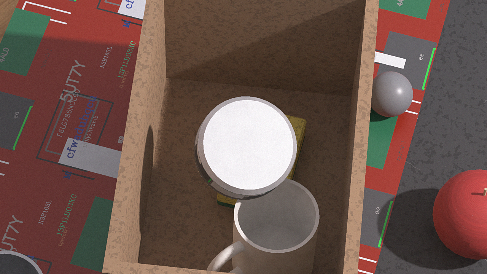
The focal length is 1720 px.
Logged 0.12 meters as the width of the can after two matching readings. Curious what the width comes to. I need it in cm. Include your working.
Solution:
Real size ≈ 12.0 cm (your figure)
There's nothing to calculate: the width is 12.0 cm.
